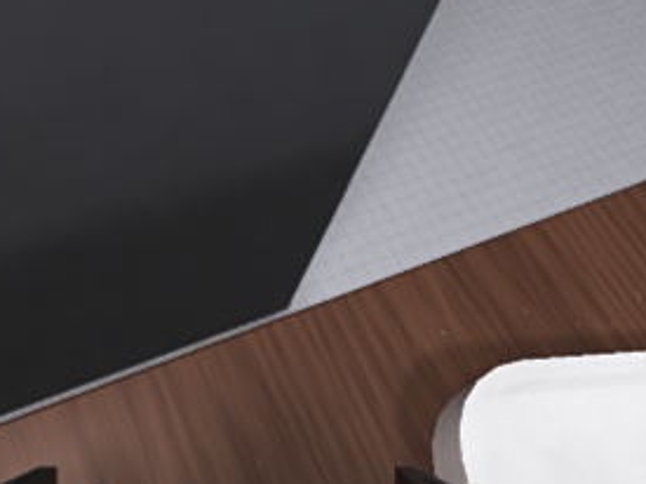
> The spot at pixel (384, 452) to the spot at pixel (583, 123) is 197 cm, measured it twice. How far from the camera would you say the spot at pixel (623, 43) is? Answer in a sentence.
The spot at pixel (623, 43) sits 231 cm from the camera.
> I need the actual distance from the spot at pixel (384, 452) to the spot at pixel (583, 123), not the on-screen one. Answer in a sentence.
The Euclidean distance from the spot at pixel (384, 452) to the spot at pixel (583, 123) measures 197 cm.
